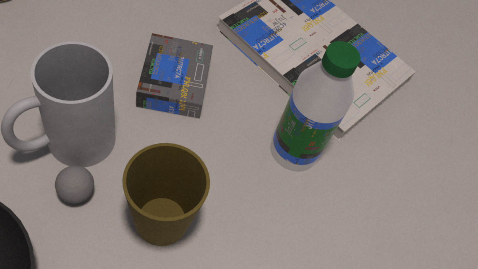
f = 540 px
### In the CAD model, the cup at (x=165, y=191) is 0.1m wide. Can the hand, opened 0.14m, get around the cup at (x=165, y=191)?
yes

